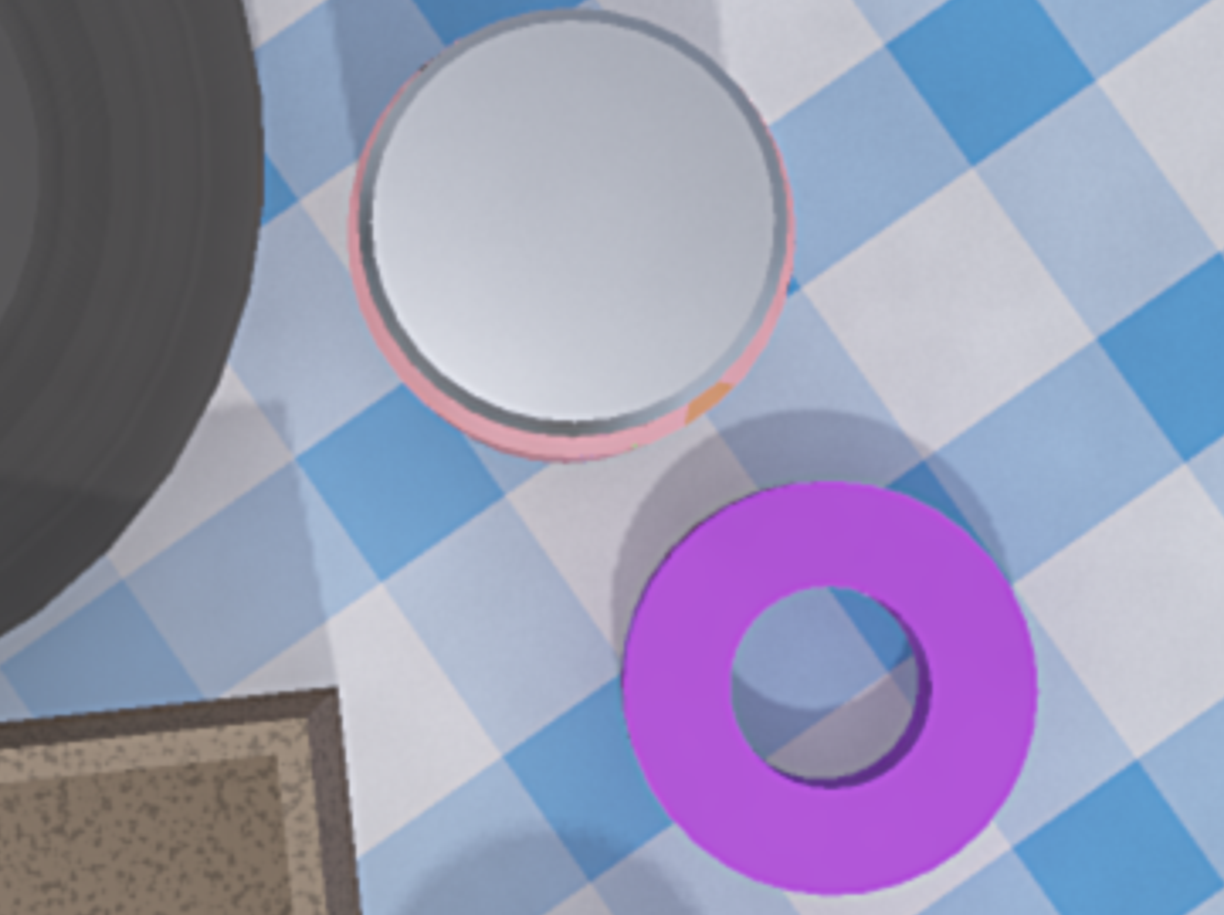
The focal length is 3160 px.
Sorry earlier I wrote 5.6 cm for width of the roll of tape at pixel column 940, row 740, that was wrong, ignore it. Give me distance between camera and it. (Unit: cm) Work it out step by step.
Actual size ≈ 6.5 cm
Edge pixels: (622, 689), (1035, 689)
Apparent size = 1035 − 622 = 413 px
Depth = focal length × actual size ÷ apparent size = 3160 × 6.5 ÷ 413 = 49.7 cm
